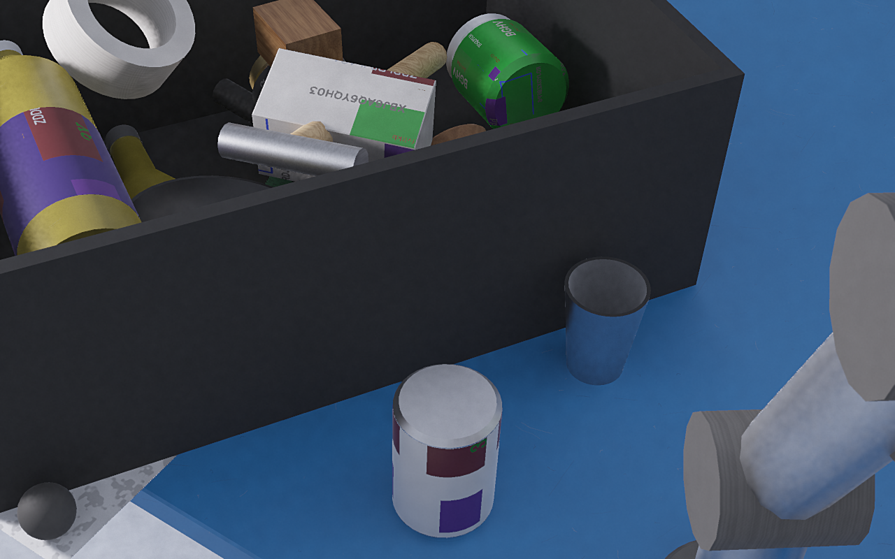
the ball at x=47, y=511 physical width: 0.04 m
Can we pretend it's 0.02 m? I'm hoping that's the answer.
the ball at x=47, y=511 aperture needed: 0.04 m
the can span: 0.13 m
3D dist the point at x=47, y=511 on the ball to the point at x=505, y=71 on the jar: 0.51 m
